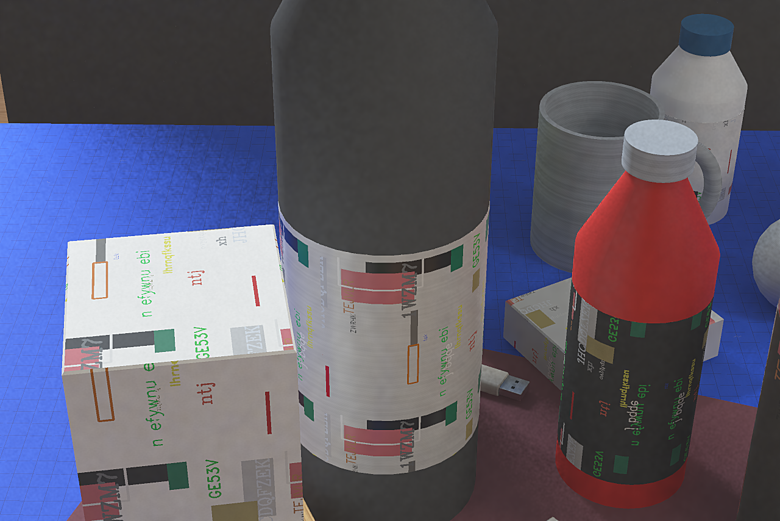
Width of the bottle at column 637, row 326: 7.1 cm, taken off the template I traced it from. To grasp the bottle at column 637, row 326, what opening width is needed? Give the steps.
Real span: about 7.1 cm (given)
No estimate is needed, so the answer is 7.1 cm.
